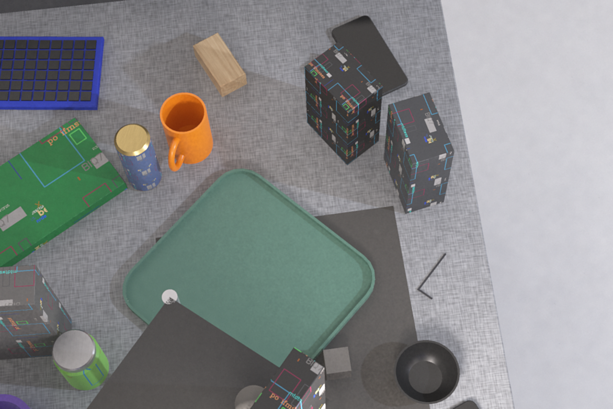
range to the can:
1.73m
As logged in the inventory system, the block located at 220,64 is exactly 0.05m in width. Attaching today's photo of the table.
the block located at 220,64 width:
0.05m
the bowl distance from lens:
1.67m
